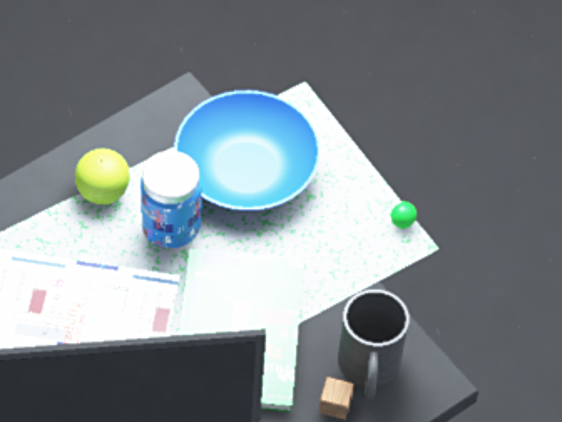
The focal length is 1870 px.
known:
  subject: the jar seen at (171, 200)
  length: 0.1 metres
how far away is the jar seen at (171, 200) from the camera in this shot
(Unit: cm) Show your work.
True size = 10.0 cm (as stated)
Opposite edges: (170, 151), (170, 247)
Size in the image = 247 - 151 = 96 px
Distance from the camera = focal length * true size / size in the image = 1870 * 10.0 / 96 = 194.8 cm
